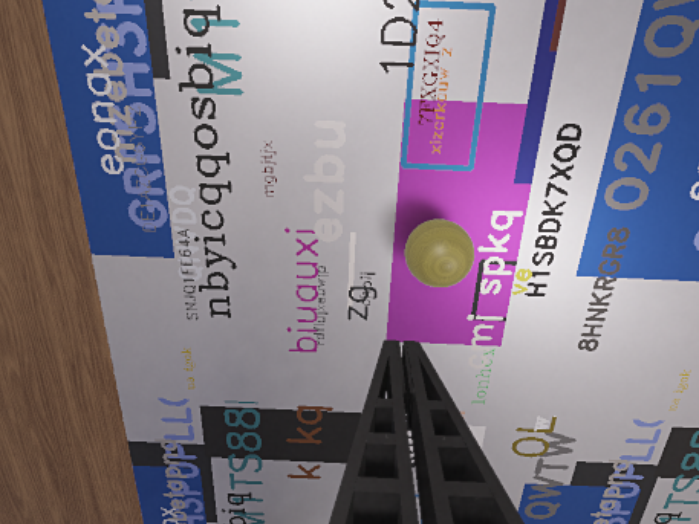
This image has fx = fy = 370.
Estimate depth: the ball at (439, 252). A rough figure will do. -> about 21cm
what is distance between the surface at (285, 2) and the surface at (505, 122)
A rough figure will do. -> about 15cm
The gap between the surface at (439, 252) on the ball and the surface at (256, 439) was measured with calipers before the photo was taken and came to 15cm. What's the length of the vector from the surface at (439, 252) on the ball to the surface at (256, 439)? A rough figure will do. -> 15cm
